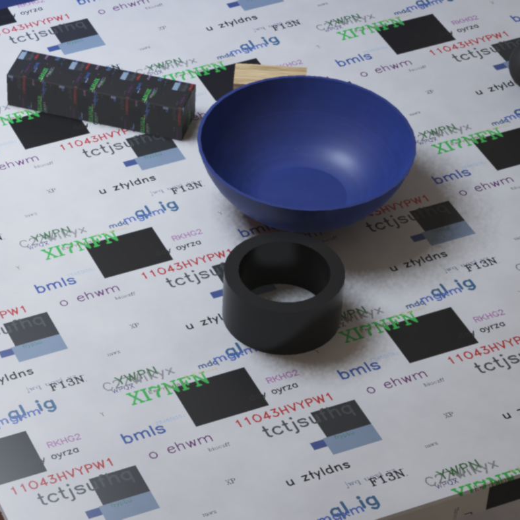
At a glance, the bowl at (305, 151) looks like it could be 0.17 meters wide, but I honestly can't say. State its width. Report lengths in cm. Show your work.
Distance ≈ 195.4 cm
Edges: (200, 154), (415, 154)
Size in pixels = 415 - 200 = 215 px
Focal length ≈ 2230 px
Actual size = distance × size in pixels / focal length = 195.4 × 215 / 2230 = 18.8 cm
